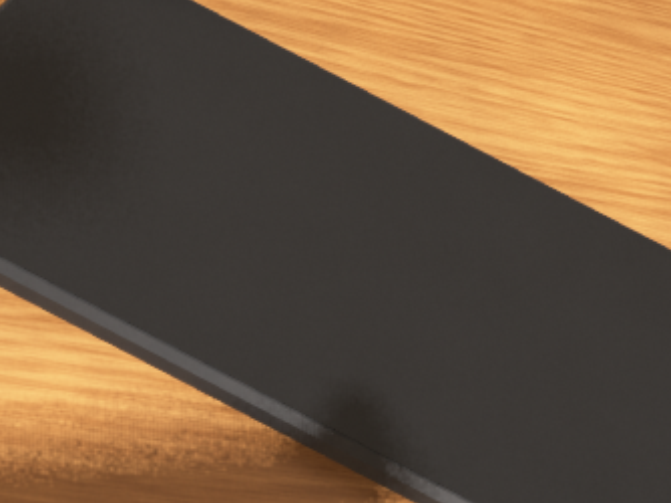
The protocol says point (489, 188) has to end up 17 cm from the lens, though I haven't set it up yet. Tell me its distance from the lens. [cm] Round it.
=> 19 cm
